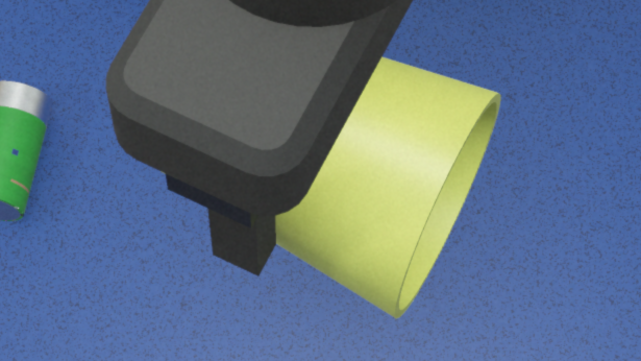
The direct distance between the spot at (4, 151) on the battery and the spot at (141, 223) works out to 75 mm.
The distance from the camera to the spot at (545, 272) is 951 mm.
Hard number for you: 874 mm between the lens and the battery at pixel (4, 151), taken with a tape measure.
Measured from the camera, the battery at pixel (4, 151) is 874 mm away.
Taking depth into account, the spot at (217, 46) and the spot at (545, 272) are 445 mm apart.
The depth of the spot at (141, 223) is 888 mm.
